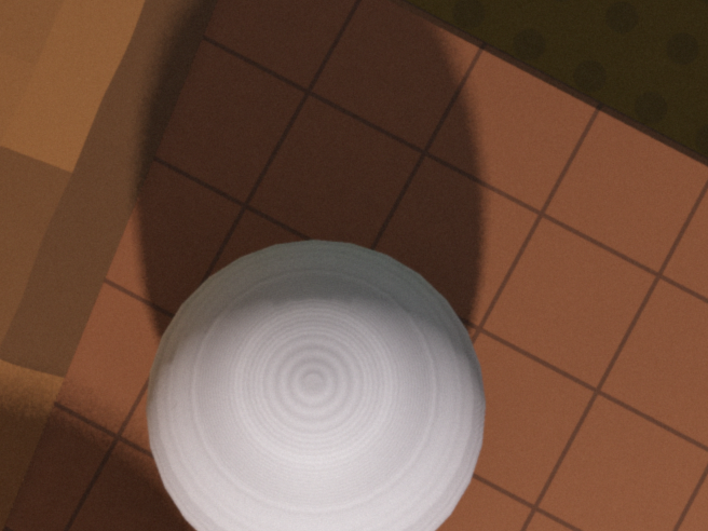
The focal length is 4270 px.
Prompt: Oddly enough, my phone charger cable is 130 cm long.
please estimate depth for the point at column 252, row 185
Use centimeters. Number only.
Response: 75

